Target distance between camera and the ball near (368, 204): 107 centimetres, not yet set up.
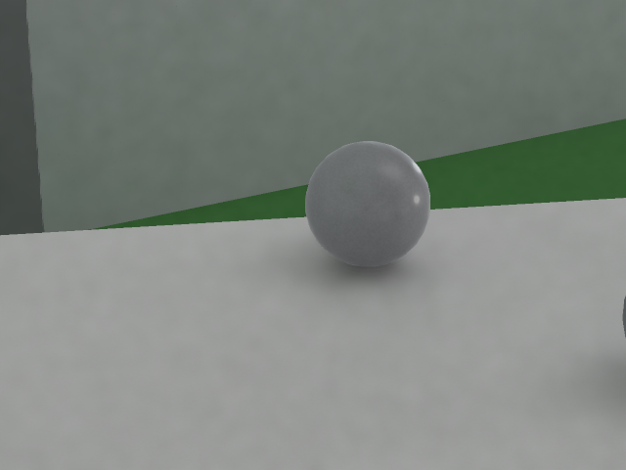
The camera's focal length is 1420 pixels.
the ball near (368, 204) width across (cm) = 4.2
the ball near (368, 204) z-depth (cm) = 46.4
